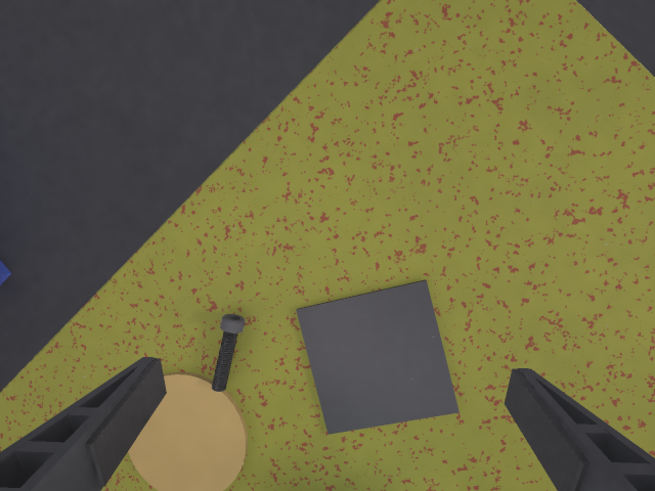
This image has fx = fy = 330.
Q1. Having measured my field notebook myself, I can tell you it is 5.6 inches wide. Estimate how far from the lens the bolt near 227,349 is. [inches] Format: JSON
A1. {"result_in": 8.7}

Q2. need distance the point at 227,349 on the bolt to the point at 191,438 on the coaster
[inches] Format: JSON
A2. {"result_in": 3}

